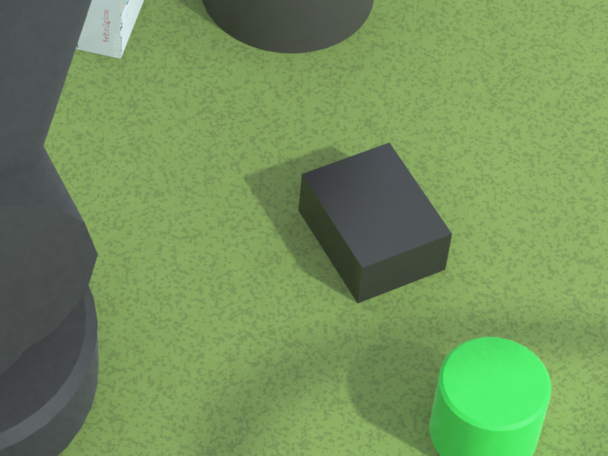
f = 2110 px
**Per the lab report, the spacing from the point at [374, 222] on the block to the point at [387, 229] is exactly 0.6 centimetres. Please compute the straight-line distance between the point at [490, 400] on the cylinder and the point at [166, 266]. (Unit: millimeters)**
Straight line: 155 millimeters.

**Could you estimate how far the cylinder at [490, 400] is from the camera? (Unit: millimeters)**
Depth: 792 millimeters.

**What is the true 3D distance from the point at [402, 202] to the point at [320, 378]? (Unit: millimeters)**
It comes to 82 millimeters.

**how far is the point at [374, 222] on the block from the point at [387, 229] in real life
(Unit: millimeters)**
The stated value is 6 millimeters.

